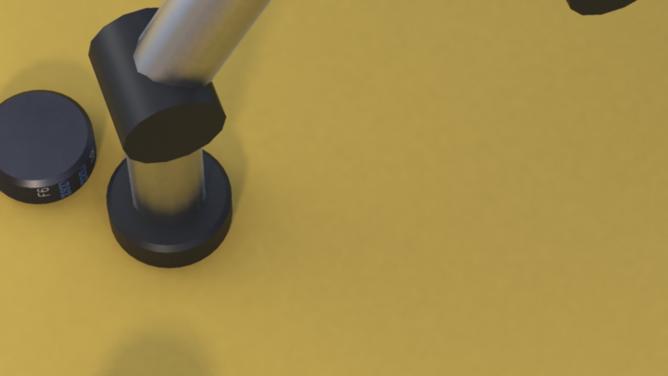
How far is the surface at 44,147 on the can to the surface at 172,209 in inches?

4.8 inches

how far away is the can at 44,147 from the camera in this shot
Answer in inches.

53 inches

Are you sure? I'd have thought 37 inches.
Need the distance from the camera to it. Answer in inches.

53 inches

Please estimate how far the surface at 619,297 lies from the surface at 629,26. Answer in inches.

9.5 inches

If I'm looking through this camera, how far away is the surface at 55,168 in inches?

52.7 inches

